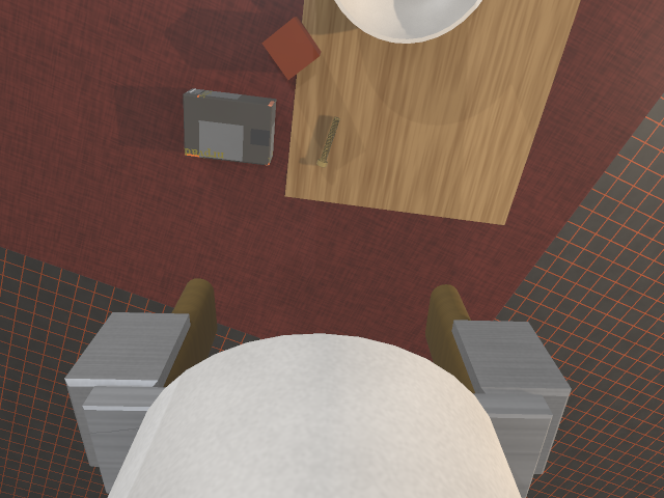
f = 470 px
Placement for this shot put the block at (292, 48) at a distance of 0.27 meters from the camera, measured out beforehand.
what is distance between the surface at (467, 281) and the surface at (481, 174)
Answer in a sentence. The Euclidean distance from the surface at (467, 281) to the surface at (481, 174) measures 0.089 meters.
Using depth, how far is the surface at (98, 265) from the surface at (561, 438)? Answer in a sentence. Going straight from the surface at (98, 265) to the surface at (561, 438) covers 1.416 meters.
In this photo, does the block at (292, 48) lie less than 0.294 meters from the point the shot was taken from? yep
